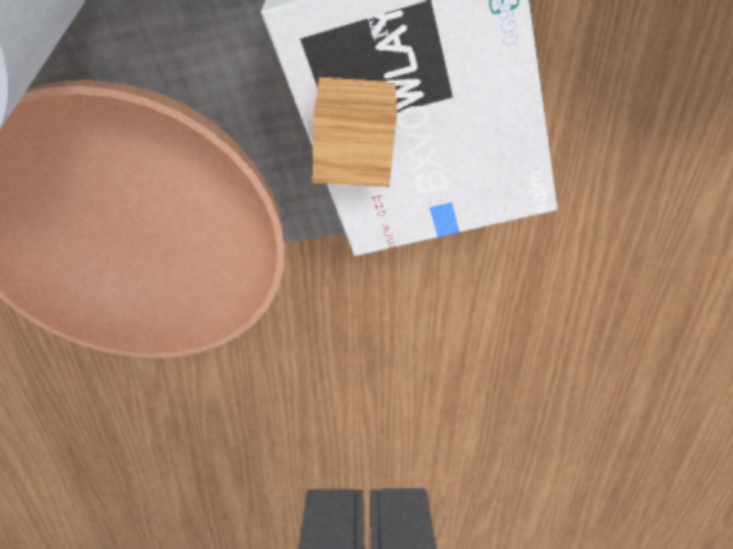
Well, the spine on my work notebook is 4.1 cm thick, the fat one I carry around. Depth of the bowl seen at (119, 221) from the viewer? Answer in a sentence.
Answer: The z-distance from the camera to the bowl seen at (119, 221) is 30.9 cm.
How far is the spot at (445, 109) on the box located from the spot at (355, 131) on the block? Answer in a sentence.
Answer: As the crow flies, the spot at (445, 109) on the box to the spot at (355, 131) on the block is 3.6 cm.
